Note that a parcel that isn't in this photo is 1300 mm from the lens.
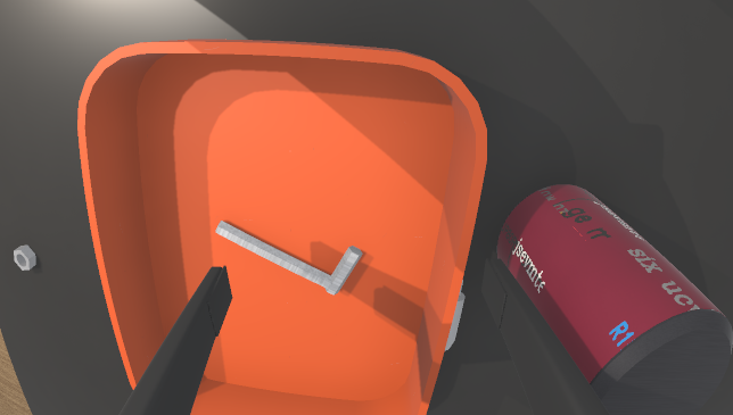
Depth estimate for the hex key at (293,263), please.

219 mm

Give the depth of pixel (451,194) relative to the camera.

193 mm

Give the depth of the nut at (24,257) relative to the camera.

229 mm

